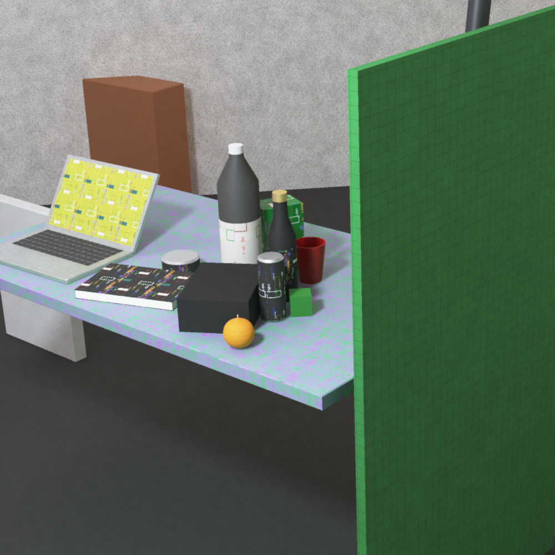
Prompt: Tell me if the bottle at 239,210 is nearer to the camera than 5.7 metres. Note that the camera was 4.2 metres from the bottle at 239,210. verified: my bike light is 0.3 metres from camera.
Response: yes

